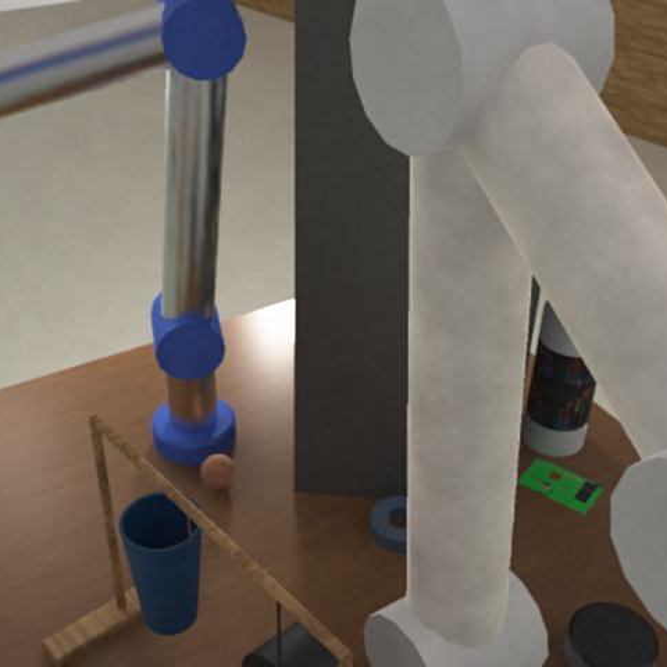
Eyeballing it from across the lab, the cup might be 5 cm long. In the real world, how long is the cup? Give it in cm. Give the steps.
Depth: about 83.0 cm
Endpoints: (150, 493), (187, 629)
Size in pixels = sqrt((187 - 150)^2 + (629 - 493)^2) = 141 px
Focal length: about 990 px
Real size = depth * size in pixels / focal length = 83.0 * 141 / 990 = 11.8 cm
